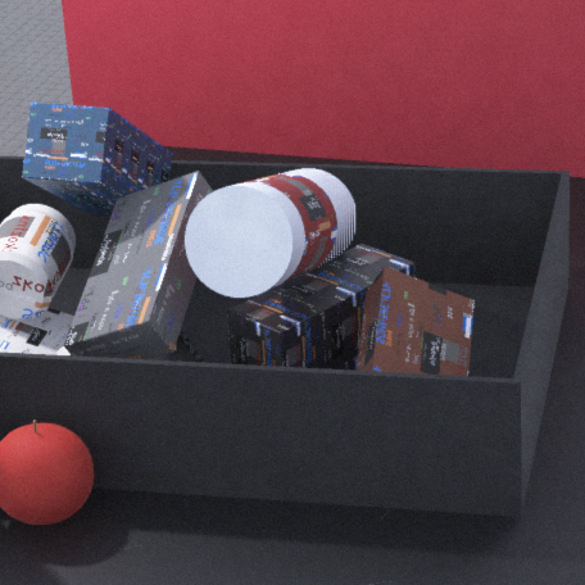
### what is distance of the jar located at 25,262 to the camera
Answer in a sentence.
The jar located at 25,262 is at a depth of 5.9 ft.

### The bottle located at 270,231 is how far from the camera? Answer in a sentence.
Seen from the camera, the bottle located at 270,231 lies at a depth of 5.3 ft.

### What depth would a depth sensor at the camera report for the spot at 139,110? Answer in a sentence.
The camera is separated from the spot at 139,110 by 7.6 ft.

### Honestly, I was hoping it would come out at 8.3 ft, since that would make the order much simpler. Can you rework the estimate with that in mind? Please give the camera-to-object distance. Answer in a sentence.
The distance between the lens and the spot at 139,110 is 7.6 ft.

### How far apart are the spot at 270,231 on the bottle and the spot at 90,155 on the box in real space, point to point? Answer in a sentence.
The Euclidean distance from the spot at 270,231 on the bottle to the spot at 90,155 on the box measures 0.7 ft.

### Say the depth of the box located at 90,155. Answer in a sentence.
The range from the camera to the box located at 90,155 is 5.8 ft.

